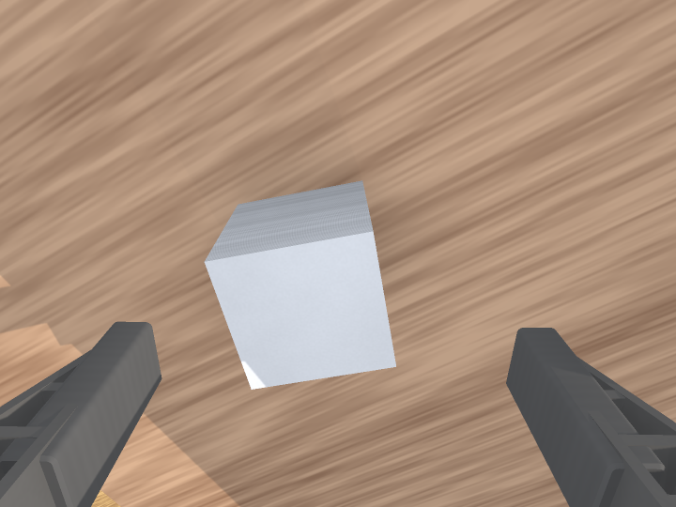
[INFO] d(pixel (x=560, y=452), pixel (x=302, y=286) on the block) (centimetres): 6.6
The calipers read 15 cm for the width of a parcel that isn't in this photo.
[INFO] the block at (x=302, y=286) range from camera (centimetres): 11.2
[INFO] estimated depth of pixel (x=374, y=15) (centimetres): 12.3
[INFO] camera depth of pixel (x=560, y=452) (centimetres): 7.1
